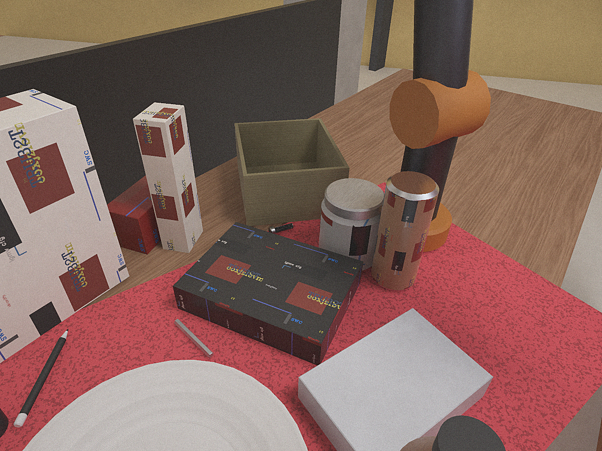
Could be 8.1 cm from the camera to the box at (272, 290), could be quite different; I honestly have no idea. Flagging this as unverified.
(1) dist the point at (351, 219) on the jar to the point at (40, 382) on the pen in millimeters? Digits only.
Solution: 337
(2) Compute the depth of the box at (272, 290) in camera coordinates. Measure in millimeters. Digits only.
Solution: 433
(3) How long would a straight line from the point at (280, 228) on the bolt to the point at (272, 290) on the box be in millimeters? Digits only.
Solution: 144
